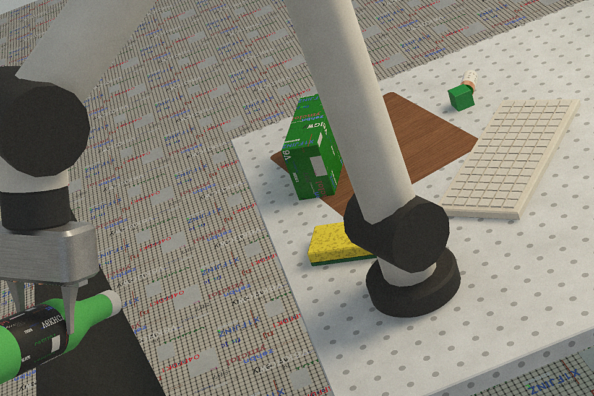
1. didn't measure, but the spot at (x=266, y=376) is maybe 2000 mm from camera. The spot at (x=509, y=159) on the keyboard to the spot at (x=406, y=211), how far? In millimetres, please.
approx. 343 mm
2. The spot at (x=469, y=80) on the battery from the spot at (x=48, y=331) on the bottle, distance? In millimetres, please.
approx. 971 mm
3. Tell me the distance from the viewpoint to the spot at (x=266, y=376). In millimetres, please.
approx. 2762 mm
